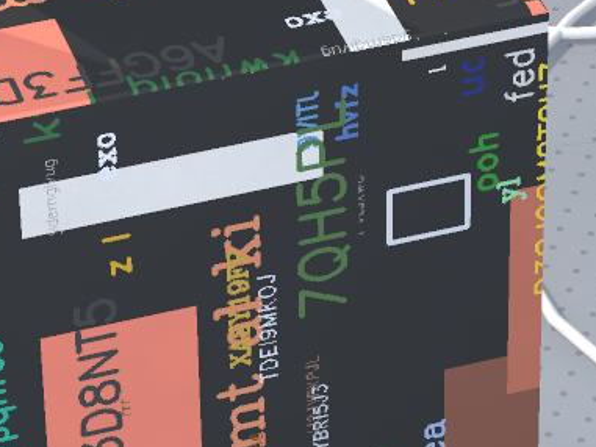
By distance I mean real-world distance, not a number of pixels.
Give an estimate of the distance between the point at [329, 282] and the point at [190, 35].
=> About 74 millimeters.
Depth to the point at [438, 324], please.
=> About 1059 millimeters.
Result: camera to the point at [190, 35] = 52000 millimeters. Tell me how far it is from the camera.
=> That 52000 millimeters doesn't fit this picture. I'd estimate 1006 millimeters.
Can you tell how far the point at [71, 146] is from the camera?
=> About 992 millimeters.
